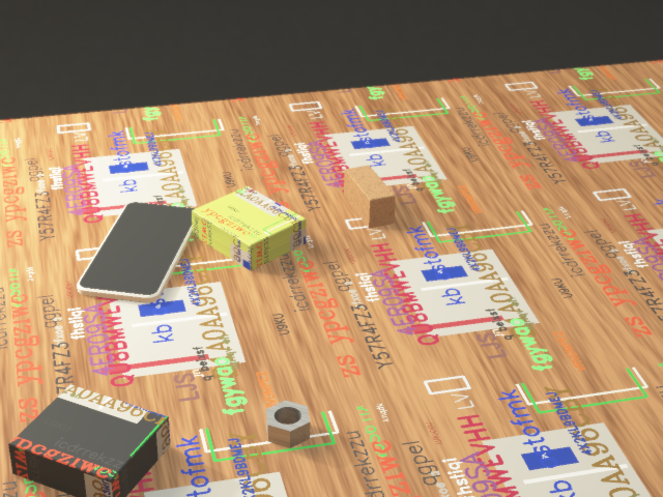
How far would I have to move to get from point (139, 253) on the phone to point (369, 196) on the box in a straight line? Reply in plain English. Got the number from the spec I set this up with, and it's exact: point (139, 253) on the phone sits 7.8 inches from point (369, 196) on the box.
Point (139, 253) on the phone and point (369, 196) on the box are 7.8 inches apart.
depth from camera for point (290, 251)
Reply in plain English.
Measured from the camera, point (290, 251) is 43 inches away.
